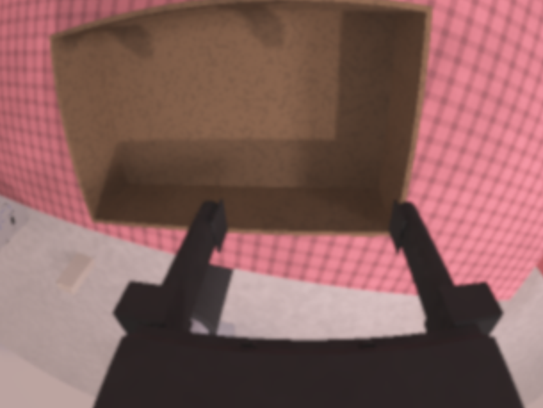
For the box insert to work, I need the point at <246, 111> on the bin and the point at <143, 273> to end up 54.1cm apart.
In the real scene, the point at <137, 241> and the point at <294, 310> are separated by 128.7cm, point to point.
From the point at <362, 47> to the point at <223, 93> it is 11.9cm.
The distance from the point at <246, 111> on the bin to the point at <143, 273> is 148cm.
